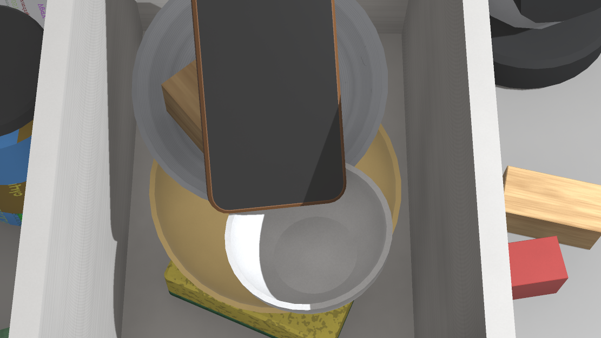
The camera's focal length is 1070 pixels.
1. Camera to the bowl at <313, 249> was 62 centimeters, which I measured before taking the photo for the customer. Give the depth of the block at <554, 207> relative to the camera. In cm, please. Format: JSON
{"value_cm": 72.3}
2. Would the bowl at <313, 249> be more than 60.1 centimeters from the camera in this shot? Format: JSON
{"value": true}
